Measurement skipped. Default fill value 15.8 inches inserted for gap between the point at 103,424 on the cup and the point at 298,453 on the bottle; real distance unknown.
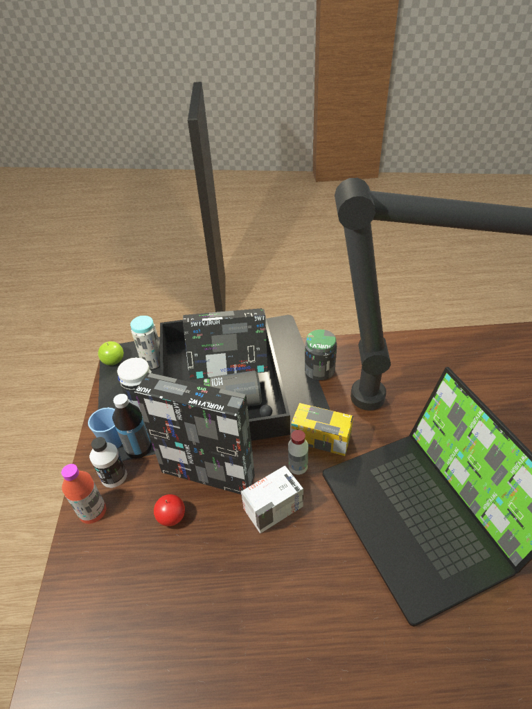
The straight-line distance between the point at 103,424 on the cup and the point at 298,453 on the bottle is 19 inches.
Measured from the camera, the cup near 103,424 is 47.7 inches away.
